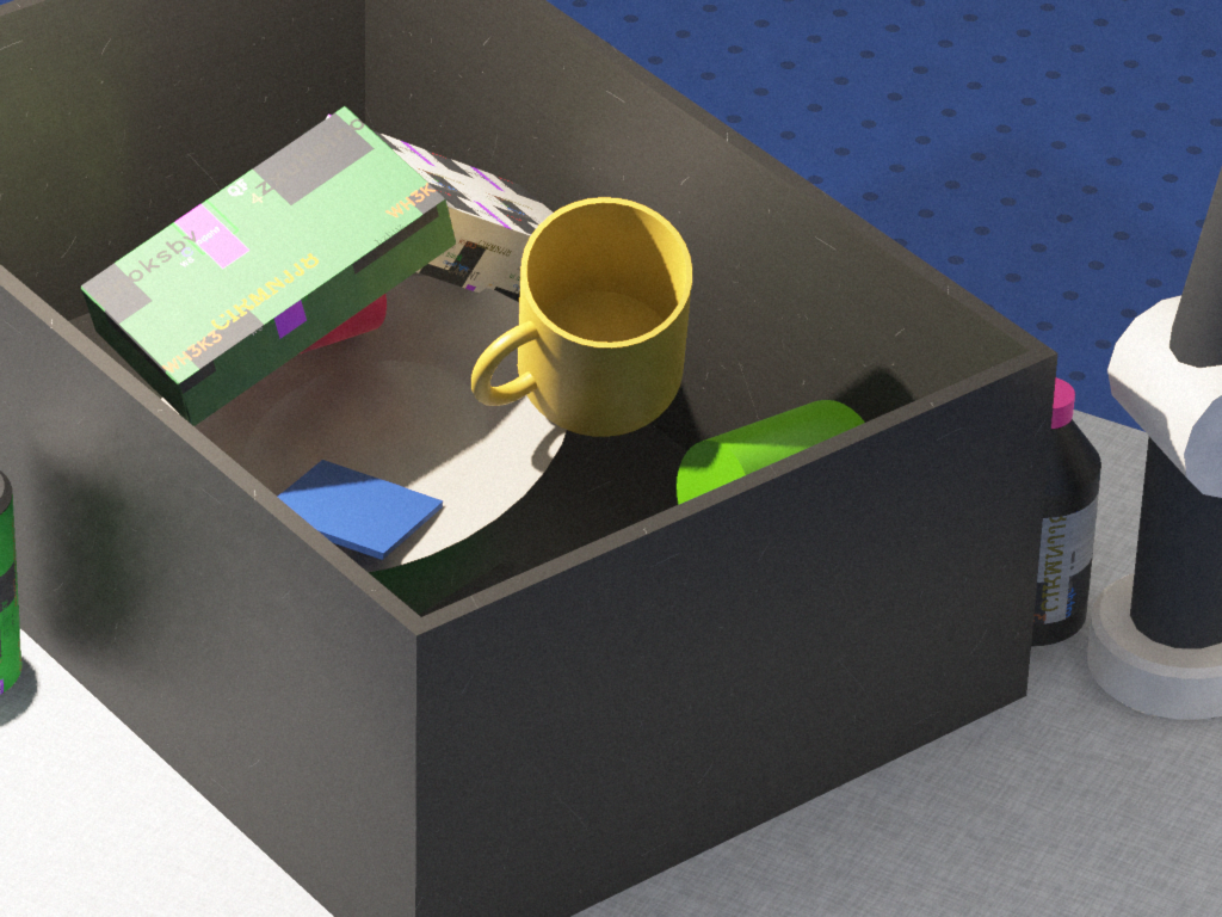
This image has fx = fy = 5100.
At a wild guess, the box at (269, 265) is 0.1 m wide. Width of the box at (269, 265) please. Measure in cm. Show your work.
Depth ≈ 265.2 cm
Endpoints: (219, 191), (321, 337)
Size in pixels = √((321 - 219)² + (337 - 191)²) = 178 px
Physical size = depth · size in pixels / focal length = 265.2 · 178 / 5100 = 9.3 cm
